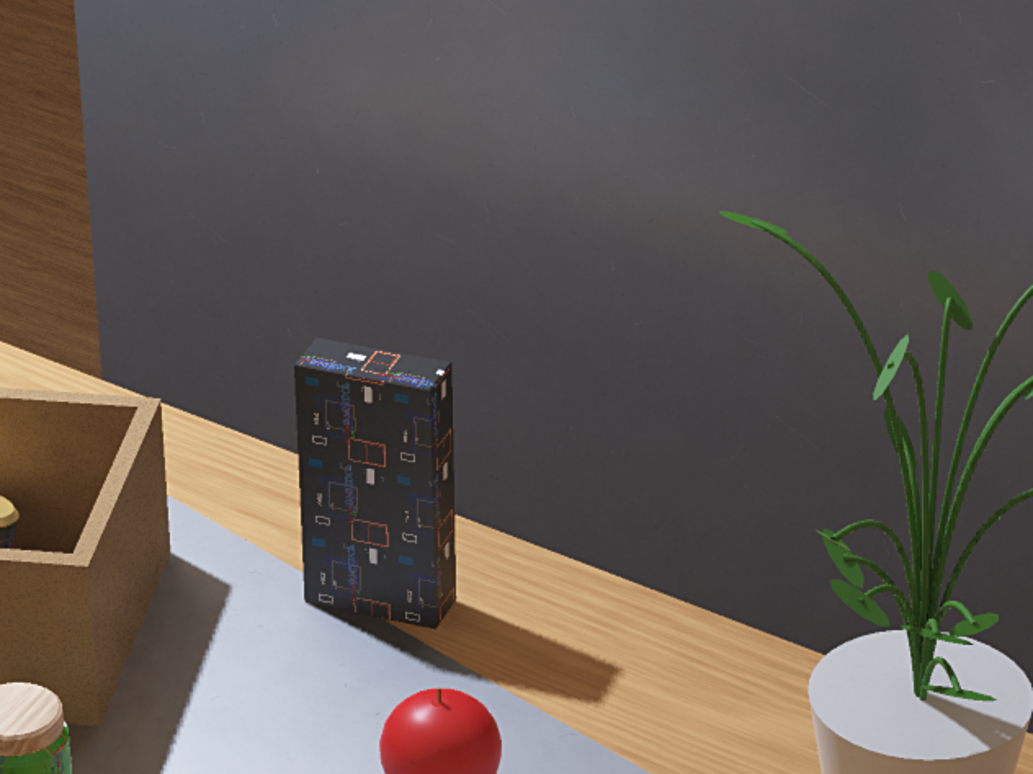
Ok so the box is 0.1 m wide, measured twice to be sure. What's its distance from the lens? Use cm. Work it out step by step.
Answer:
Real size = 10.0 cm (as stated)
Endpoints: (300, 484), (453, 481)
Apparent size = sqrt((453 - 300)**2 + (484 - 481)**2) = 153 px
Focal length ~ 3840 px
Depth = focal length * real size / apparent size = 3840 * 10.0 / 153 = 251.0 cm
